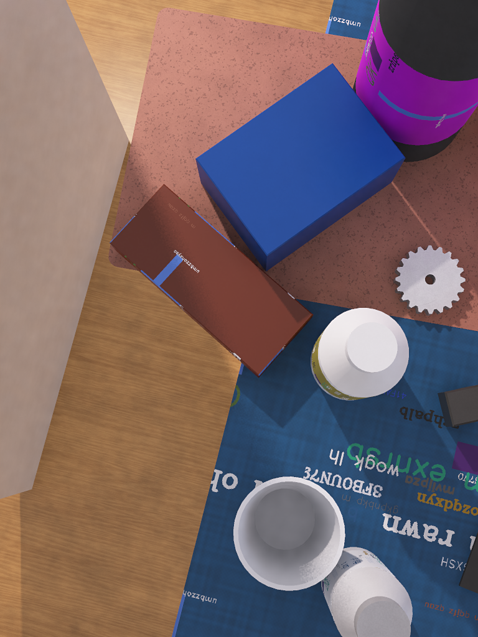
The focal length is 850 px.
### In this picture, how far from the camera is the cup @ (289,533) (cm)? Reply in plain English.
Measured from the camera, the cup @ (289,533) is 61.2 cm away.

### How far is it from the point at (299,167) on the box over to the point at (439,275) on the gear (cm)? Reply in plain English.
Taking depth into account, the point at (299,167) on the box and the point at (439,275) on the gear are 13.5 cm apart.

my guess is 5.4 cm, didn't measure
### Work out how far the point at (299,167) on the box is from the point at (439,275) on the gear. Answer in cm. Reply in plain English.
The straight-line distance between the point at (299,167) on the box and the point at (439,275) on the gear is 13.5 cm.

